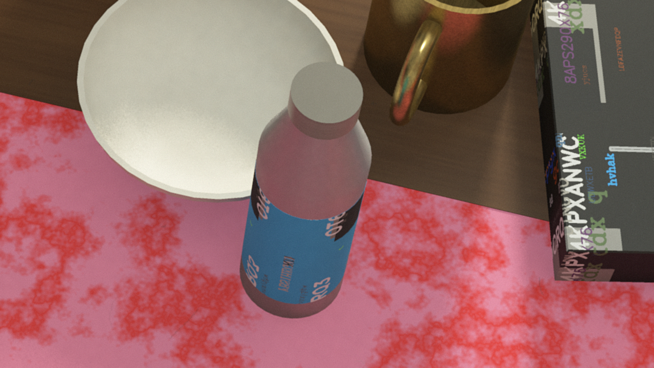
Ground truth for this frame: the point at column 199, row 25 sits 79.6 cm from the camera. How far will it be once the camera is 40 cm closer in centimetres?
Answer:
39.6 cm
